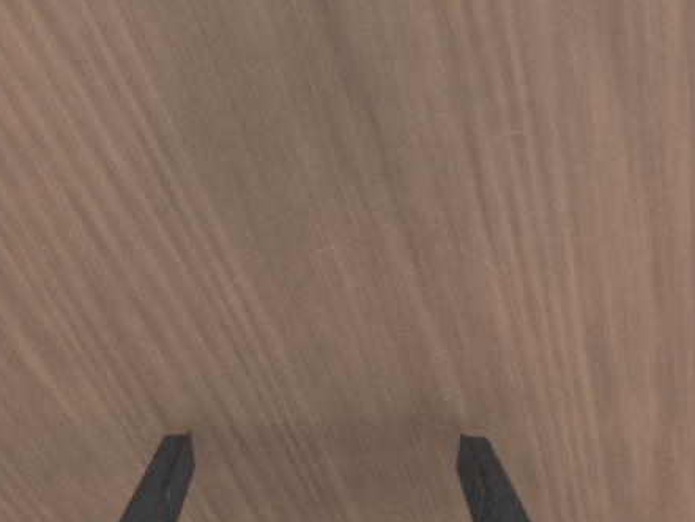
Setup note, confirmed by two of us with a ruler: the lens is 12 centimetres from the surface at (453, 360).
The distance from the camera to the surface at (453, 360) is 12 centimetres.
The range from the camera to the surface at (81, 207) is 10.5 centimetres.
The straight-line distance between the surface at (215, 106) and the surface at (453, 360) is 7.2 centimetres.
